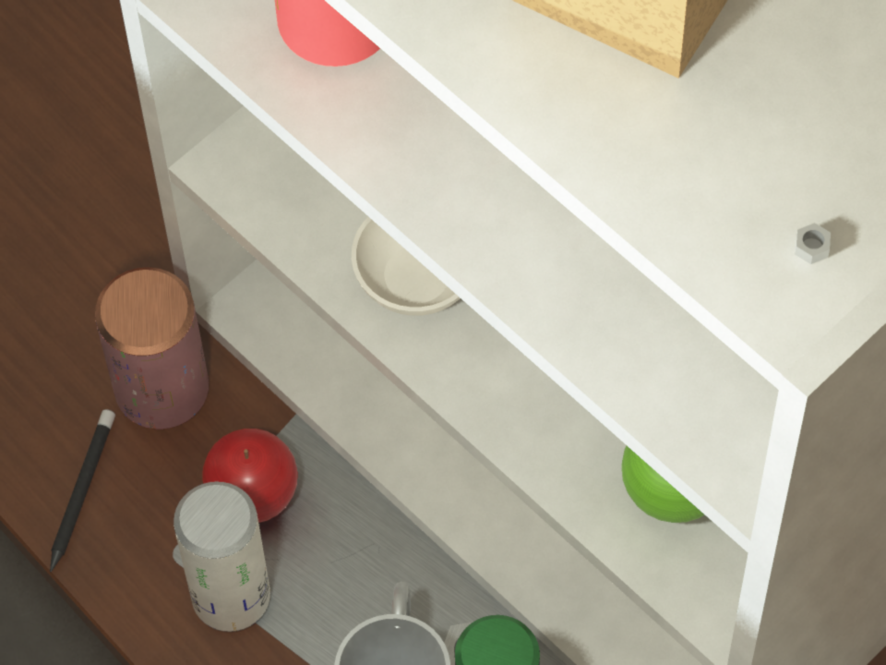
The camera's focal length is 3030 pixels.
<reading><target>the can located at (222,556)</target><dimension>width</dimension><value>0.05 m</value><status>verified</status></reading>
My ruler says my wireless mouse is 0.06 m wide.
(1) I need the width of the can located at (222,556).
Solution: 0.05 m.
